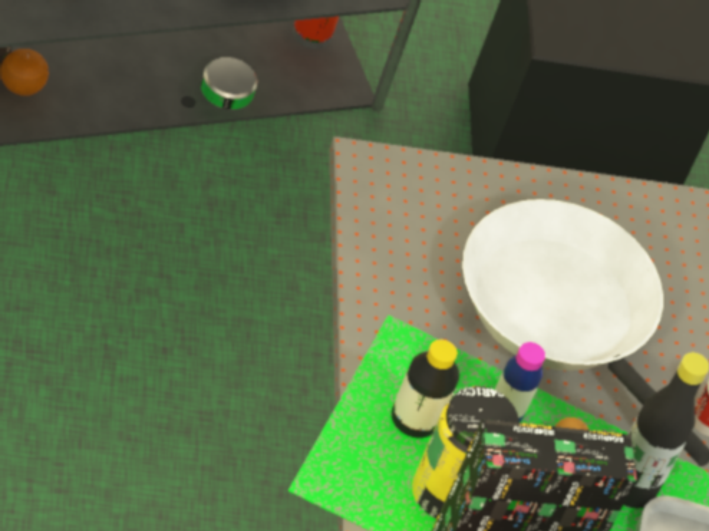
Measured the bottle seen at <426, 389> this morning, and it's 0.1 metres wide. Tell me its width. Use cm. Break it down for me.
Physical size ≈ 10.0 cm, as given
There's nothing to calculate: the width is 10.0 cm.
